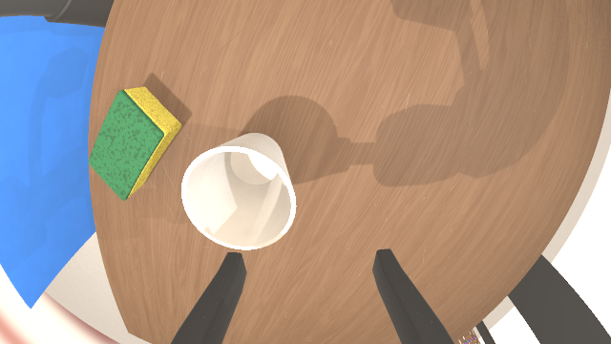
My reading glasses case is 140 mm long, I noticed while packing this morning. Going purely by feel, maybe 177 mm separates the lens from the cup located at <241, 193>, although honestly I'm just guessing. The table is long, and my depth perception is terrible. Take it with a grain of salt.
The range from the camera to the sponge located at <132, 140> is 154 mm.
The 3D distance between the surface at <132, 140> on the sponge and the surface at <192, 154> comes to 61 mm.
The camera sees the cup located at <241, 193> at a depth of 196 mm.
